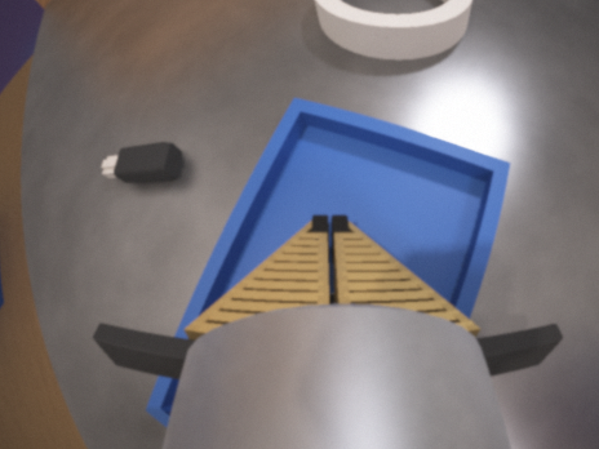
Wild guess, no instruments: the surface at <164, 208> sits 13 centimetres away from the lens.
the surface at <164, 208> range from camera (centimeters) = 15.8
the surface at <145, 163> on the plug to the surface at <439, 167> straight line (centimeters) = 14.6
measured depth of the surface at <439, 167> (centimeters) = 12.7
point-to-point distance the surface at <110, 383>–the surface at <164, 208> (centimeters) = 10.4
